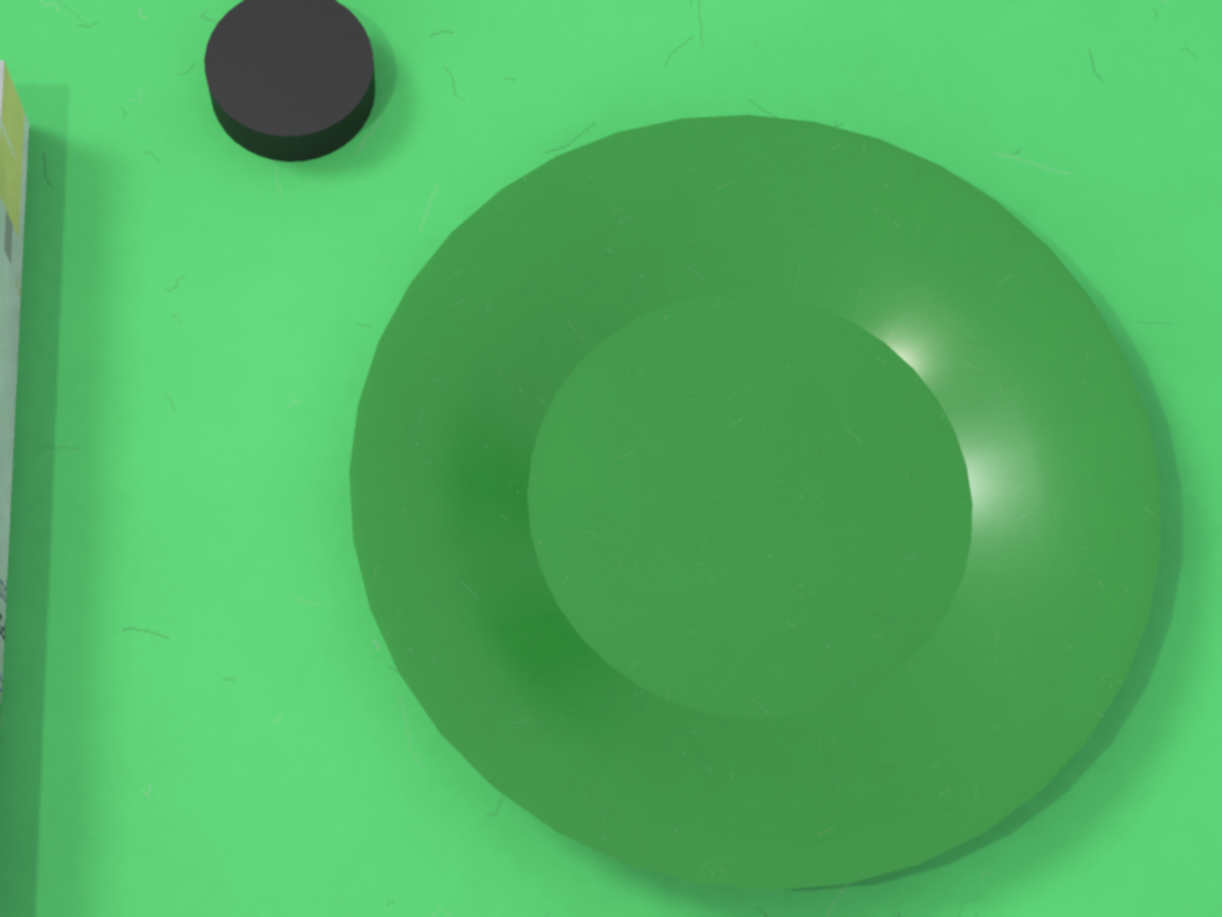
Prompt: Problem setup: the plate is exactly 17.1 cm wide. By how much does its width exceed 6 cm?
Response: That would be 11.1 cm.

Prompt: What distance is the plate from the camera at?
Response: The depth at the plate is 46.4 cm.

